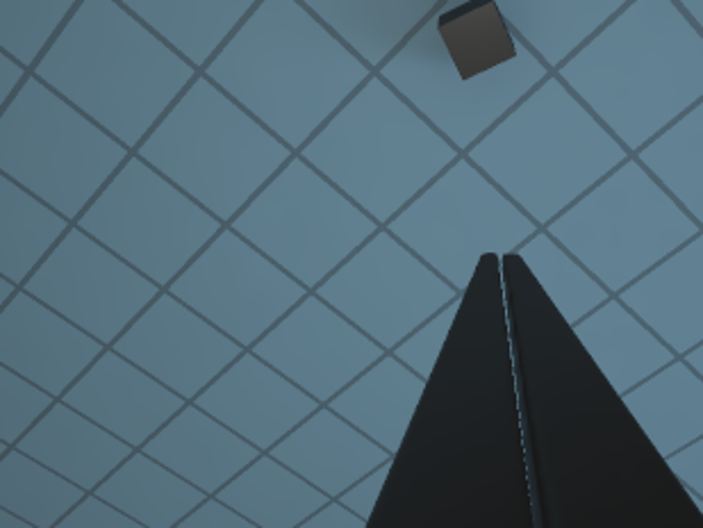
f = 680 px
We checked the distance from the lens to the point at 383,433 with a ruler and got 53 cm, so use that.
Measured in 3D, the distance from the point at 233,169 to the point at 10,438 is 31.3 cm.
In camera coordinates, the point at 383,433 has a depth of 53 cm.
